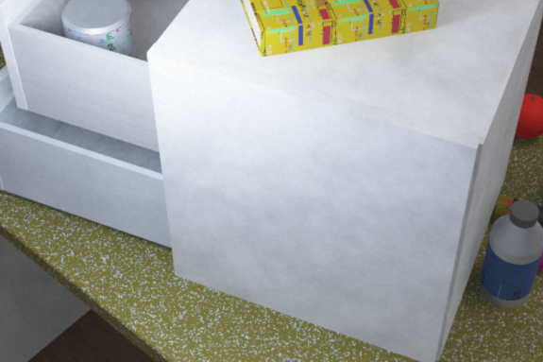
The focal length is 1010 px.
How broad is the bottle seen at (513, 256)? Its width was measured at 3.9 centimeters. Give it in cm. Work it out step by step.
Actual size = 3.9 cm (from the question)
So the width is 3.9 cm.
